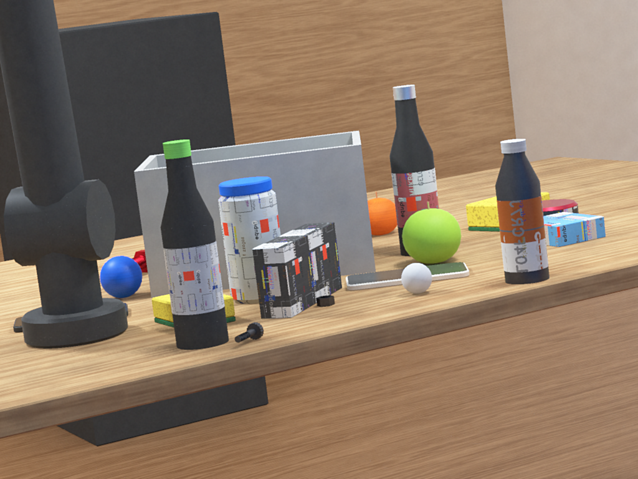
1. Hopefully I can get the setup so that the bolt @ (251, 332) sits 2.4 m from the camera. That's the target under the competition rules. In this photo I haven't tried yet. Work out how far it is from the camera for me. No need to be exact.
1.9 m.
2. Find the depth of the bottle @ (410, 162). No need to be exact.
2.4 m.
